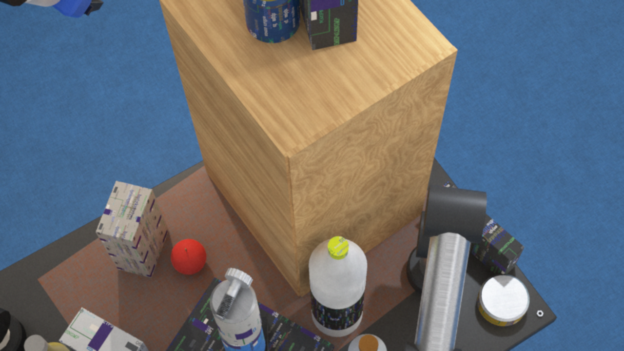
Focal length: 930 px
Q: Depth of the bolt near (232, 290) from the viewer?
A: ~4.2 ft
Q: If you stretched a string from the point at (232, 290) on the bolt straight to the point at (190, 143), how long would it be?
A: ~4.4 ft
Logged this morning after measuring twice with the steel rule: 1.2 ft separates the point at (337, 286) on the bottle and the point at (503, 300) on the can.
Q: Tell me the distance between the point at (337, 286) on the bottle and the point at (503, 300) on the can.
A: 1.2 ft
